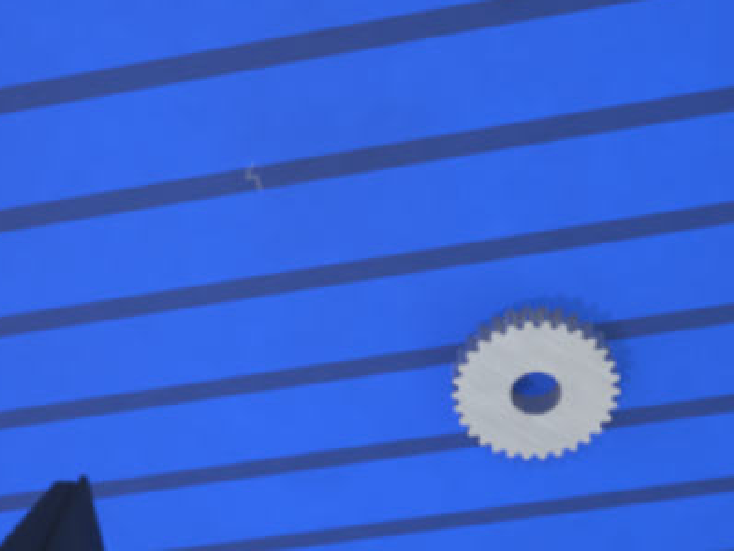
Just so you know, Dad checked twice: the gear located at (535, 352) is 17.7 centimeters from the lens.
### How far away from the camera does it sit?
17.7 centimeters

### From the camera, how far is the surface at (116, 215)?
17.7 centimeters

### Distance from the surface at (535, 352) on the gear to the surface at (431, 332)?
2 centimeters

